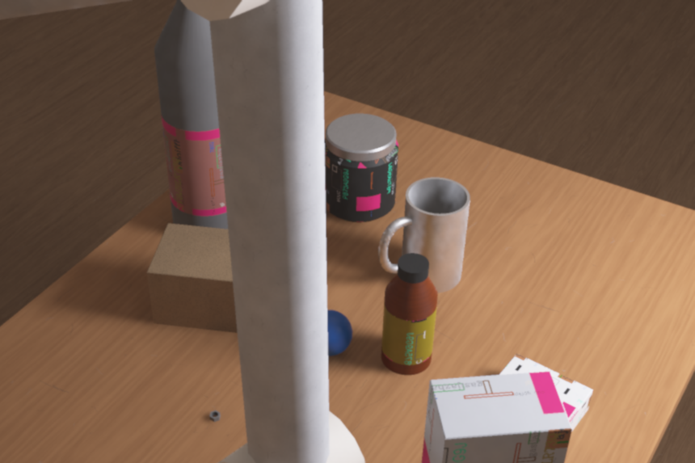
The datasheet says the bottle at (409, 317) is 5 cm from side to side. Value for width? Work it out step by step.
Real size: about 5.0 cm, as given
There's nothing to calculate: the width is 5.0 cm.
